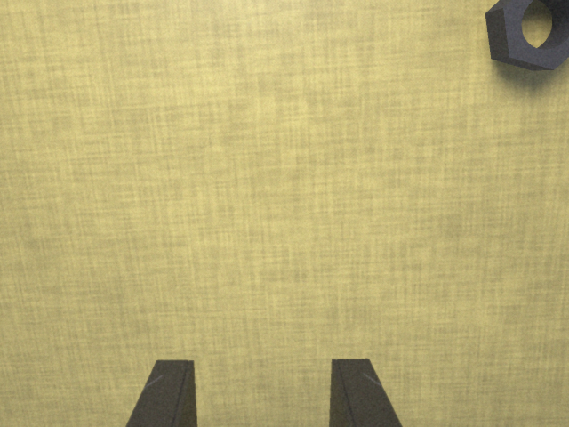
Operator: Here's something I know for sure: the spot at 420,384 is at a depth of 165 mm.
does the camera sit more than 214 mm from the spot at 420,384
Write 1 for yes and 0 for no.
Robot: 0
